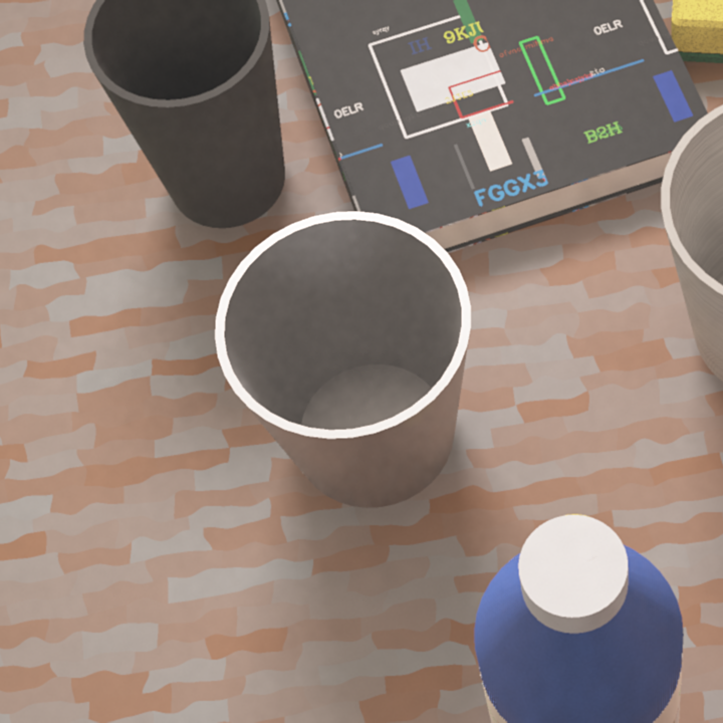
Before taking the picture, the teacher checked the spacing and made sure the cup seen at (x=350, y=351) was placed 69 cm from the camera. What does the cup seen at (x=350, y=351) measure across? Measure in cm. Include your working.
Depth ≈ 69.0 cm (given)
Endpoints: (267, 429), (458, 269)
Apparent size = √((458 − 267)² + (429 − 269)²) = 249 px
Focal length ≈ 2010 px
Real size = depth × apparent size / focal length = 69.0 × 249 / 2010 = 8.5 cm
